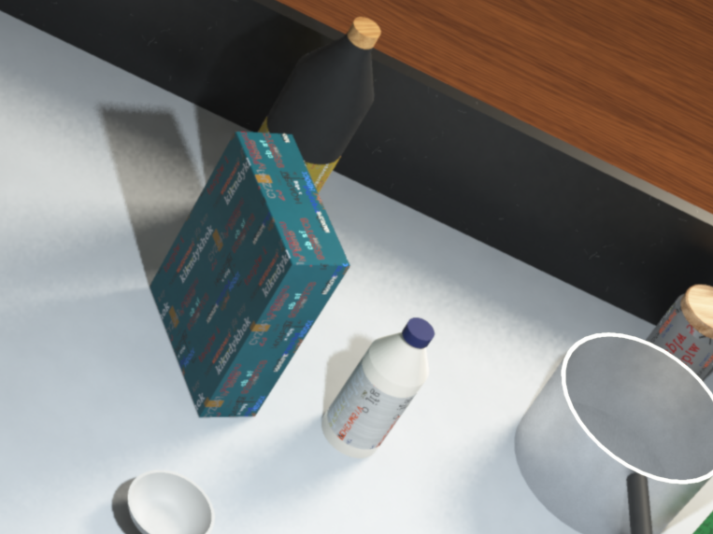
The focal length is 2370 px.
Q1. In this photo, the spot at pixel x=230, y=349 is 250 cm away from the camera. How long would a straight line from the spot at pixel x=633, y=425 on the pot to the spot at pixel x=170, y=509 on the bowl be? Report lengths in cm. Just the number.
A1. 66

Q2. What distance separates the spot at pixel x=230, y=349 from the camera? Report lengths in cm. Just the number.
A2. 250

